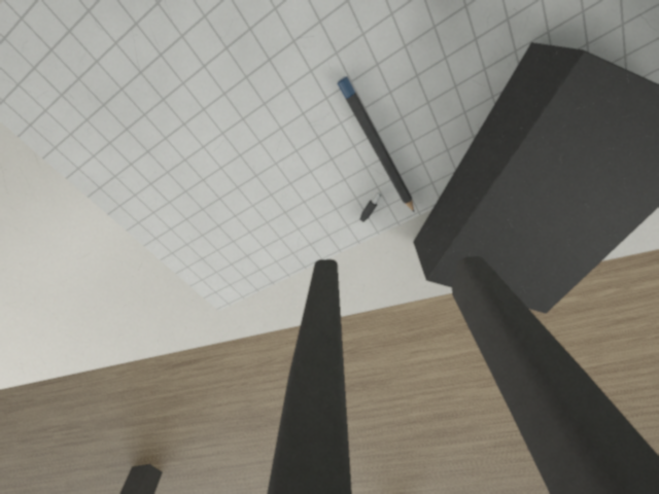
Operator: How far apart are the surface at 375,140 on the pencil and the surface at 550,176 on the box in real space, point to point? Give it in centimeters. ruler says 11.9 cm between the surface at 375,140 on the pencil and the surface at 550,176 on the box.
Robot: It comes to 11.9 cm.
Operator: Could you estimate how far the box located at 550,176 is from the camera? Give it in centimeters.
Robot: 20.9 cm from the camera.
